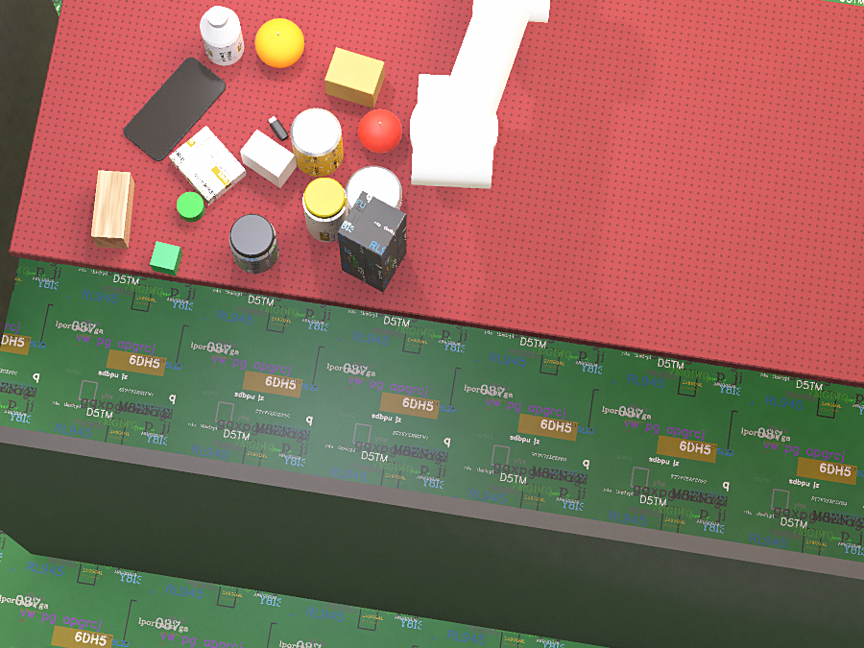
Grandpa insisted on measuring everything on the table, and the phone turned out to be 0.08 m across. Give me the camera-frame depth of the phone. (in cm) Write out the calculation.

Actual size = 8.0 cm (from the question)
Edge pixels: (155, 92), (193, 125)
Apparent size = √((193 - 155)² + (125 - 92)²) = 50 px
Focal length ≈ 2260 px
Distance = focal length · actual size / apparent size = 2260 · 8.0 / 50 = 361.6 cm
